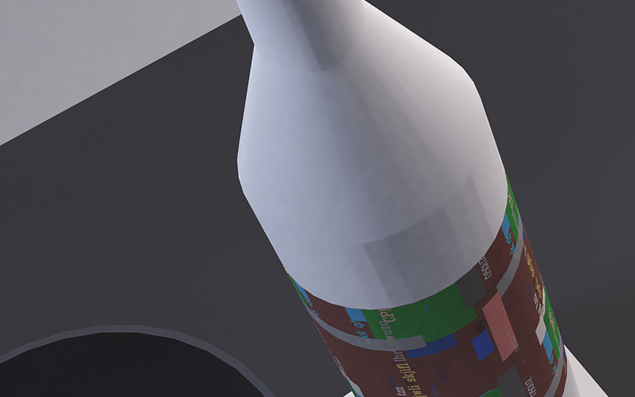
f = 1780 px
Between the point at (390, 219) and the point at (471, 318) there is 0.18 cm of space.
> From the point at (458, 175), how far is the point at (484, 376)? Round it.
10 cm.
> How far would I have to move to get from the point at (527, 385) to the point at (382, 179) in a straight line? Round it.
13 cm.
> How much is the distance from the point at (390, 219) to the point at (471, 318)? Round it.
Roughly 6 cm. The 0.18 cm figure must have the wrong number or unit.
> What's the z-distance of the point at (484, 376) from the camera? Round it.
58 cm.
